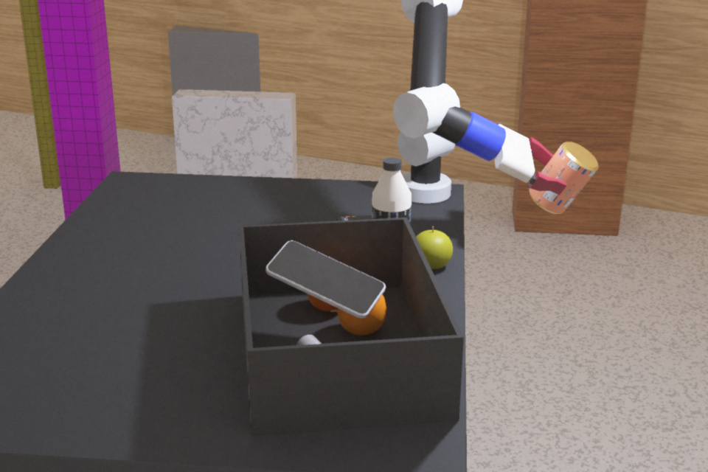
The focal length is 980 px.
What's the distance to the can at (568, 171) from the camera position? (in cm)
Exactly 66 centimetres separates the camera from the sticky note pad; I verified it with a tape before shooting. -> 167 centimetres
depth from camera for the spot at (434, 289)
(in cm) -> 131 centimetres
